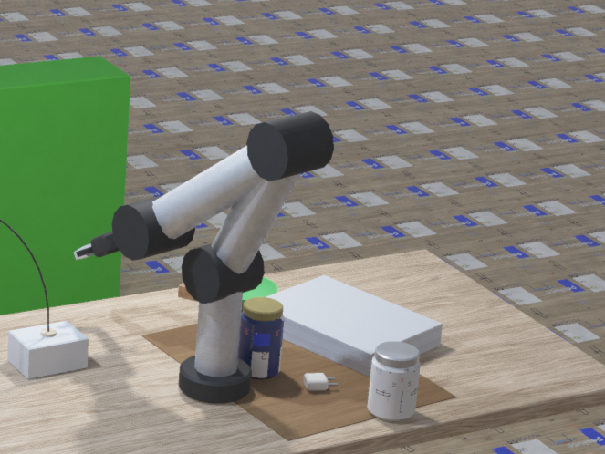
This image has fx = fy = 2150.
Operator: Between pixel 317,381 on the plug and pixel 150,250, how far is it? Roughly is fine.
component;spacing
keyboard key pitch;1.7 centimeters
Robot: 35 centimeters
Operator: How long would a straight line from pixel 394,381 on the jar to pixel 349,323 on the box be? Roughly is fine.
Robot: 27 centimeters
